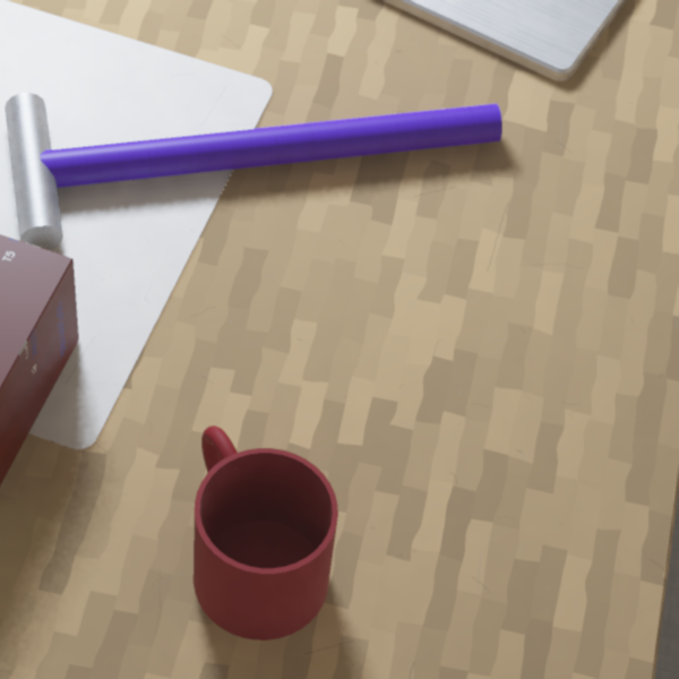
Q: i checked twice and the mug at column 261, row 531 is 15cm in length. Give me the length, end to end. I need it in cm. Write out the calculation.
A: Physical span: about 15.0 cm (your figure)
So the length is 15.0 cm.
